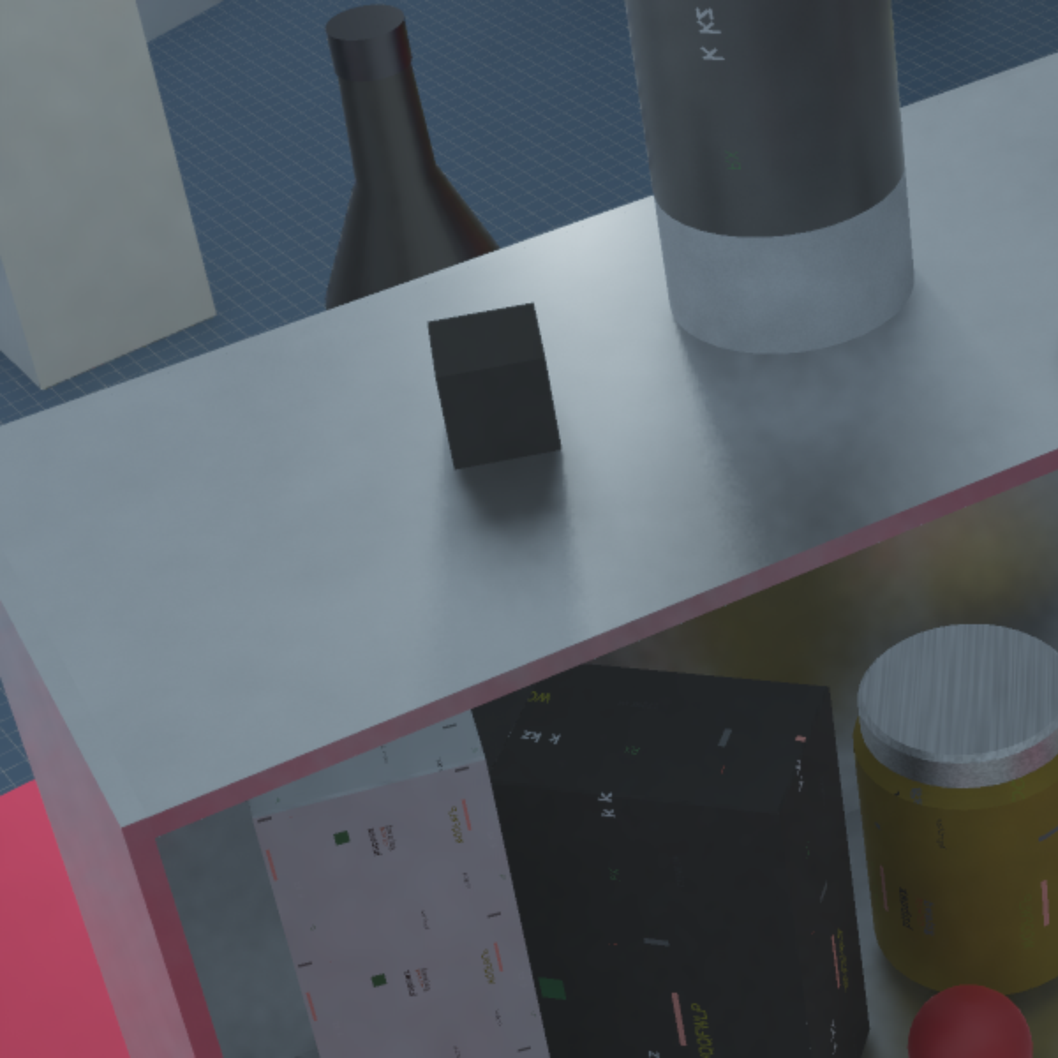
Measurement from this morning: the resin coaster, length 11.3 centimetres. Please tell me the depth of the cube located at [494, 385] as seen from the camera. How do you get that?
Physical span ≈ 4.3 cm
Endpoints: (480, 313), (507, 459)
Span in the image = √((507 − 480)² + (459 − 313)²) = 148 px
Focal length ≈ 2780 px
Depth = focal length × physical span ÷ span in the image = 2780 × 4.3 ÷ 148 = 80.8 cm
